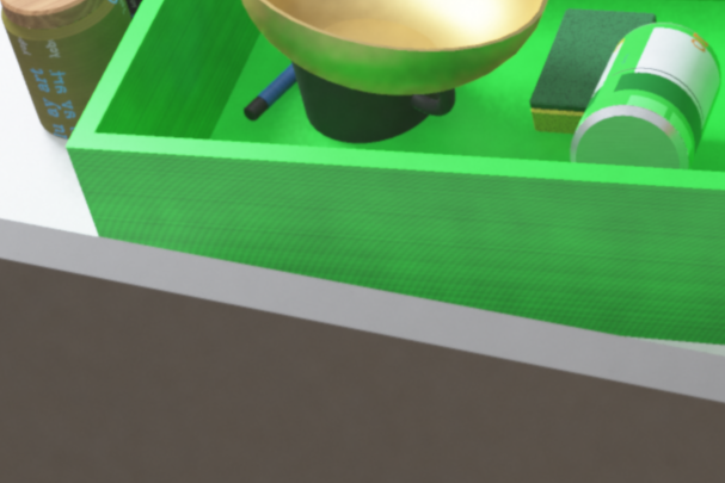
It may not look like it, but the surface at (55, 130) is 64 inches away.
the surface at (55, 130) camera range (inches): 64
